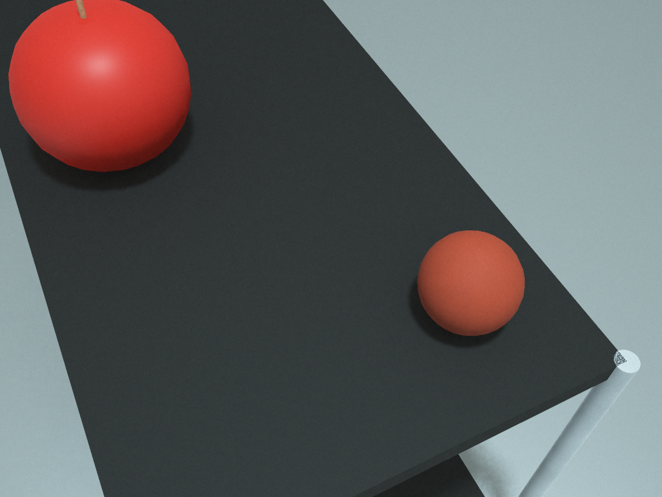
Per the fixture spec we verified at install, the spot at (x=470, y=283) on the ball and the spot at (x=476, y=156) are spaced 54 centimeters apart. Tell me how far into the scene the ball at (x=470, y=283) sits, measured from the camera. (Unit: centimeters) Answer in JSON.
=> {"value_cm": 31.3}
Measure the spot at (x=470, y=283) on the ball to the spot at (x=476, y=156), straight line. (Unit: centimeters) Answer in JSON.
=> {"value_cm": 54}
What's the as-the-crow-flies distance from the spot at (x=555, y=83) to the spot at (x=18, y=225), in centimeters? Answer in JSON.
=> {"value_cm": 66.8}
